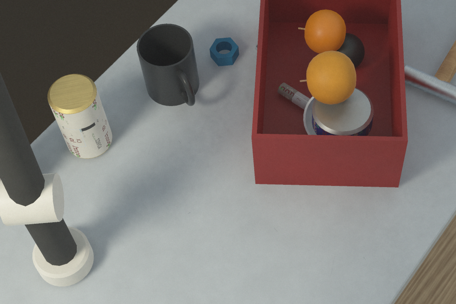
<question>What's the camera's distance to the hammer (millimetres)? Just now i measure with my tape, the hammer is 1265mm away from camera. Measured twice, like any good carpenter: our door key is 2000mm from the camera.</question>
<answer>1265</answer>
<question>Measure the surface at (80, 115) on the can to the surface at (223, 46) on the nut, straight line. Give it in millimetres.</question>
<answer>282</answer>
